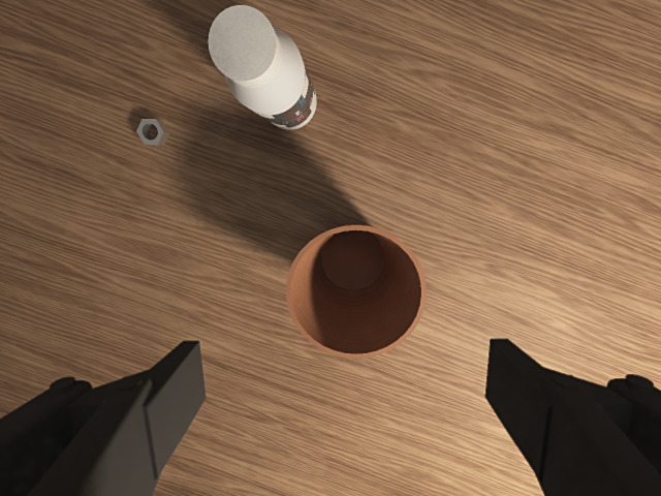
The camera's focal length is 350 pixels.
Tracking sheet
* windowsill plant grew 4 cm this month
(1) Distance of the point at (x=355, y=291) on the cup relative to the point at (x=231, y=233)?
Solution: about 11.8 cm
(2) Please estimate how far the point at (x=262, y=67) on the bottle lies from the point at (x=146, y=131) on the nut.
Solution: about 17.6 cm
